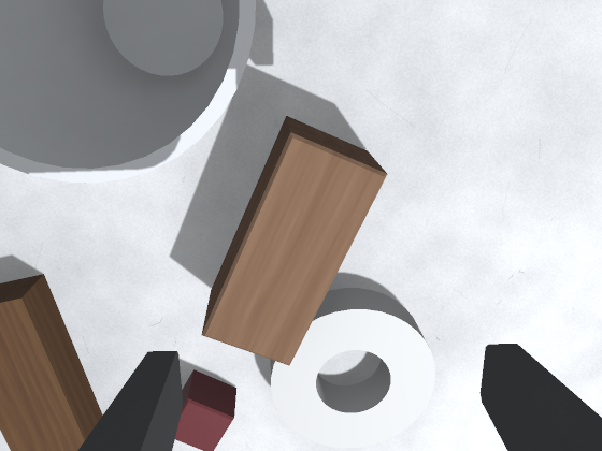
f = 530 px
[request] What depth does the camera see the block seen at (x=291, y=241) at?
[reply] 180 mm
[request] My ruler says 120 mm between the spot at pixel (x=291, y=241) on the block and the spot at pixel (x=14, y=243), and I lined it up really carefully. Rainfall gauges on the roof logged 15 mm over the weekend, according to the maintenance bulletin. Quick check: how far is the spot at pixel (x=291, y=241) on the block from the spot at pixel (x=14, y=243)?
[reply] 120 mm
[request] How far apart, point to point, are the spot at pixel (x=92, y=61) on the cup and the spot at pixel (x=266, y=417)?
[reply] 176 mm
